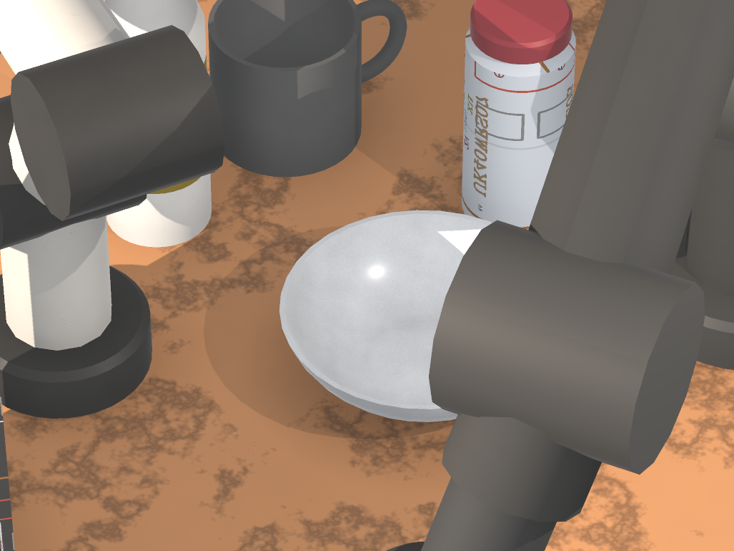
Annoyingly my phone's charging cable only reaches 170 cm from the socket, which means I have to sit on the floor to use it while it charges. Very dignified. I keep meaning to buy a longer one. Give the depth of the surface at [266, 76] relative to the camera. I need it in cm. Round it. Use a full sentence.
Relative to the camera, the surface at [266, 76] sits at a depth of 220 cm.
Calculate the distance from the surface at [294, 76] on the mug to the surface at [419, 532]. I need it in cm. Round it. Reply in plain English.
Straight-line distance, the surface at [294, 76] on the mug to the surface at [419, 532]: 30 cm.
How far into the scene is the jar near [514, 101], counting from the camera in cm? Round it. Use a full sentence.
The distance from the camera to the jar near [514, 101] is 213 cm.
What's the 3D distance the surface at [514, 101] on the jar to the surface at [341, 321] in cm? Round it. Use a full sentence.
The segment joining the surface at [514, 101] on the jar and the surface at [341, 321] has a length of 15 cm.
